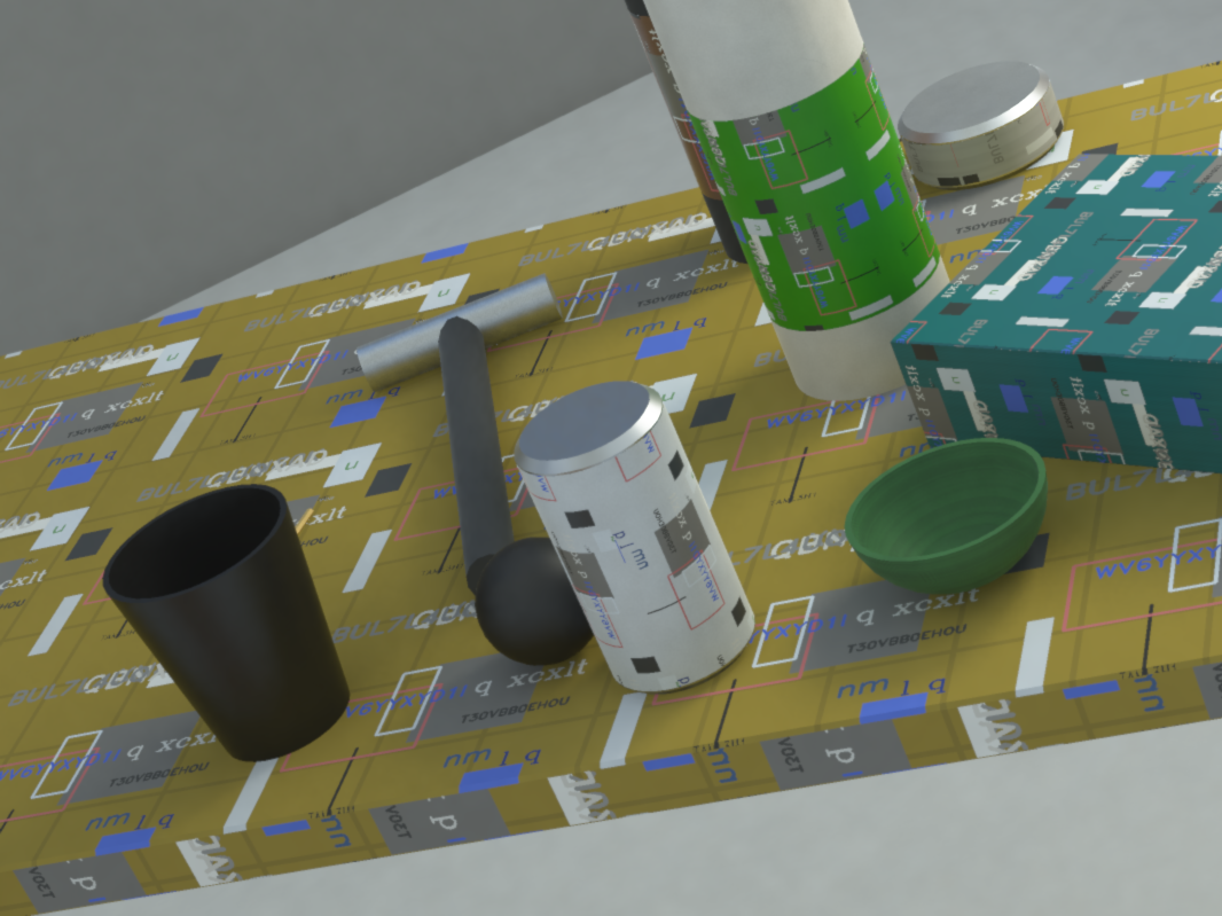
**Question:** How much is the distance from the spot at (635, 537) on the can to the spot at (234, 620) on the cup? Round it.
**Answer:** ~0.2 metres

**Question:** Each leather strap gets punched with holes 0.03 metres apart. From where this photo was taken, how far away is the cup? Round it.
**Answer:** ~1.3 metres

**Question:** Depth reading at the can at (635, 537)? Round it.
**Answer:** ~1.2 metres

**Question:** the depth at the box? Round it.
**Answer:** ~1.3 metres

